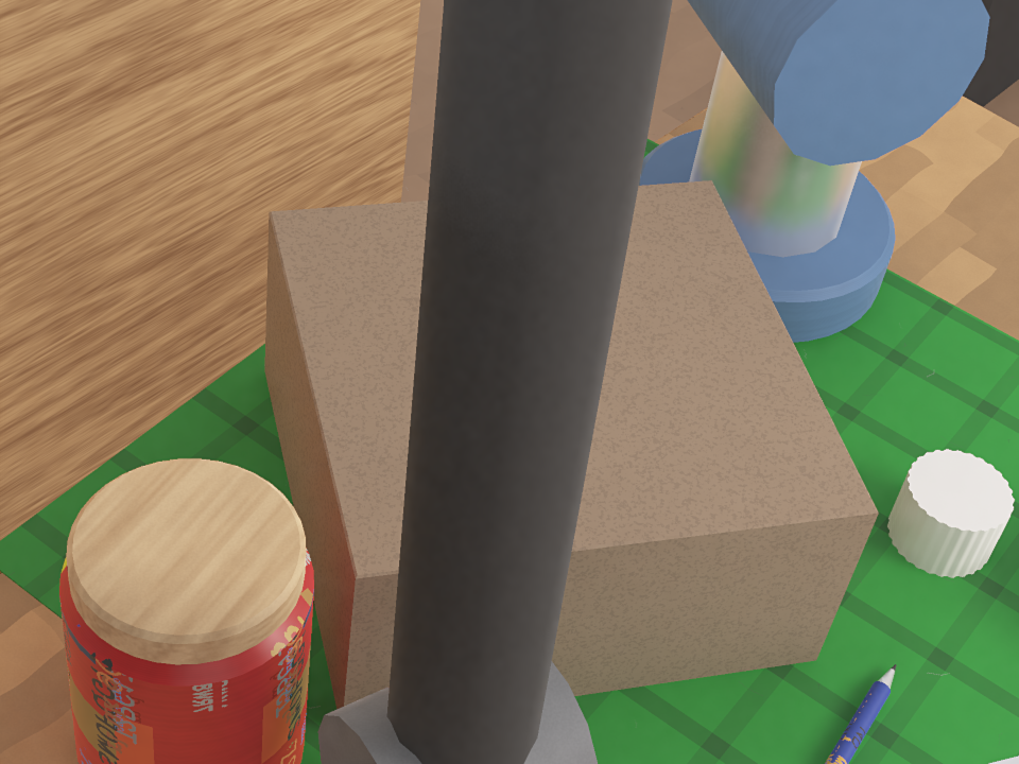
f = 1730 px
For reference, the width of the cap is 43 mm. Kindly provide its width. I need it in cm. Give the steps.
True size ≈ 4.3 cm, as given
So the width is 4.3 cm.
